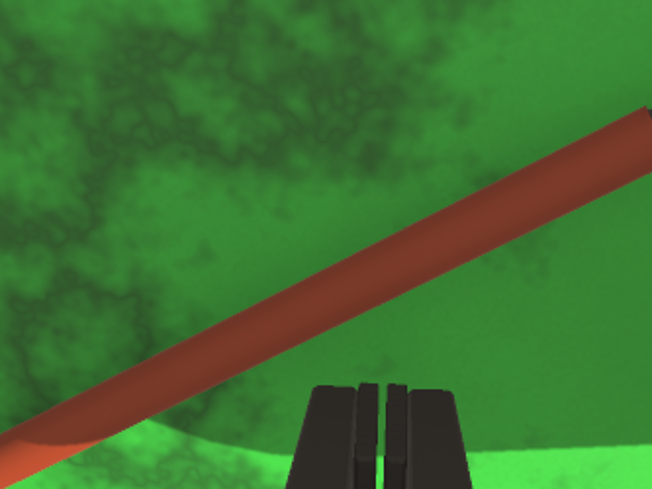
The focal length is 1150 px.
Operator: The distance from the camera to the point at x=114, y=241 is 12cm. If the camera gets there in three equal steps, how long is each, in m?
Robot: 0.04 meters
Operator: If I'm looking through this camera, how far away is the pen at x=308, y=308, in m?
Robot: 0.114 meters
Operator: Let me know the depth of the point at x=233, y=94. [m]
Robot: 0.112 meters
